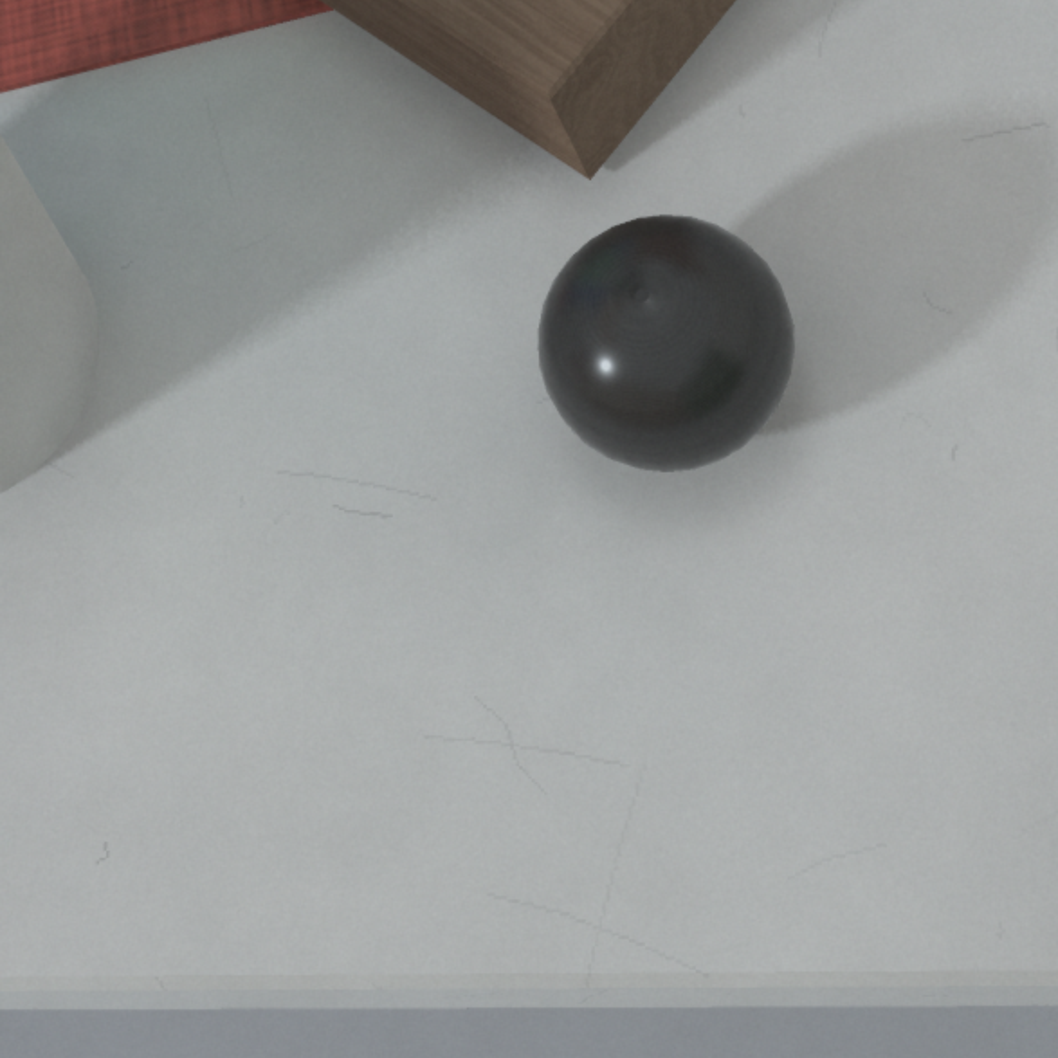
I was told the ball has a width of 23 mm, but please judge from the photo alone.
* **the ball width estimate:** 39 mm
